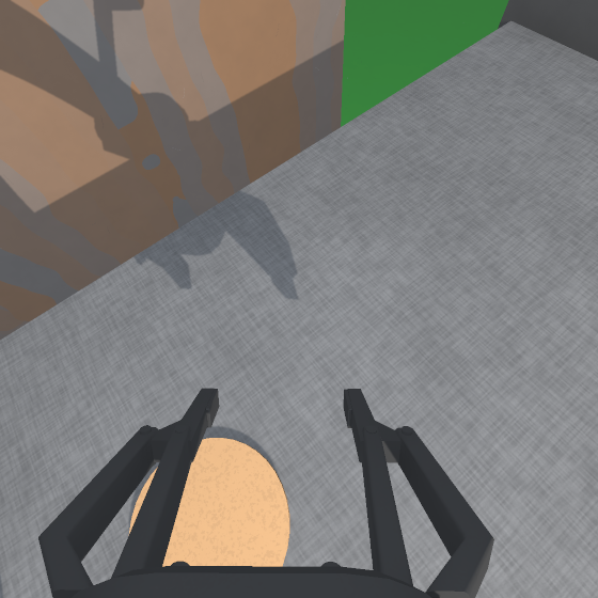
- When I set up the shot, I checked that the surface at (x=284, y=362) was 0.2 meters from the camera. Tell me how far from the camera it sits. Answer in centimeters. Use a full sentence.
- The distance from the camera to the surface at (x=284, y=362) is 20 cm.
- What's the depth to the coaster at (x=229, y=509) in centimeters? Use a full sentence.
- The coaster at (x=229, y=509) sits 16.8 cm from the camera.
